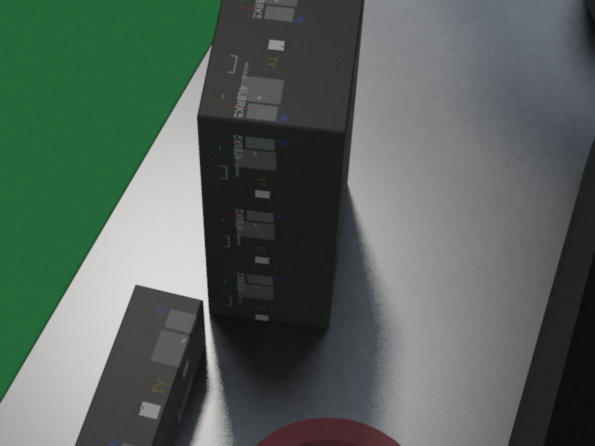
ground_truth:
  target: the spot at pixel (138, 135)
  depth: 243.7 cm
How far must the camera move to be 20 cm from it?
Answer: 223.7 cm
